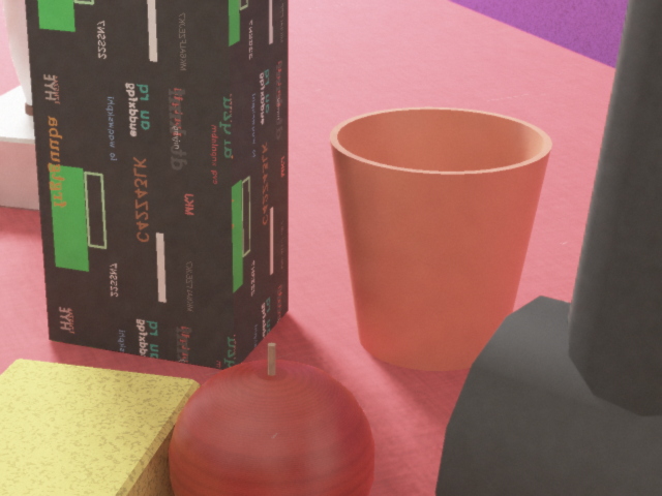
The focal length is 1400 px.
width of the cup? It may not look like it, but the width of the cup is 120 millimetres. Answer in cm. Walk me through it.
Actual span ≈ 12.0 cm (your figure)
There's nothing to calculate: the width is 12.0 cm.
